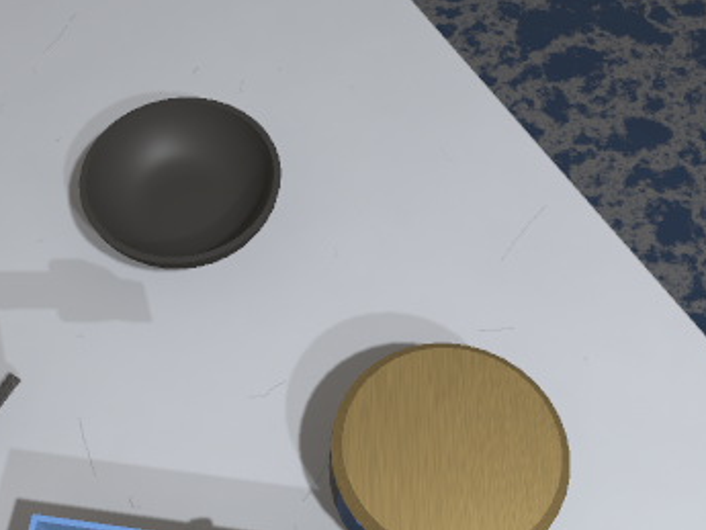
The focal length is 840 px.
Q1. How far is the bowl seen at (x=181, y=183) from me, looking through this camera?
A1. 15.3 inches

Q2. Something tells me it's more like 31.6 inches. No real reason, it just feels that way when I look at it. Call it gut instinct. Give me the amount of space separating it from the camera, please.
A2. 15.3 inches

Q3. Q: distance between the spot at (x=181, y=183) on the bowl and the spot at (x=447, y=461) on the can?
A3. 7.1 inches

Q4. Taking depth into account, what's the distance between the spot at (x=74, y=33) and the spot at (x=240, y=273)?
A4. 6.7 inches

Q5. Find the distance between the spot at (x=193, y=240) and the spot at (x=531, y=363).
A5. 6.1 inches

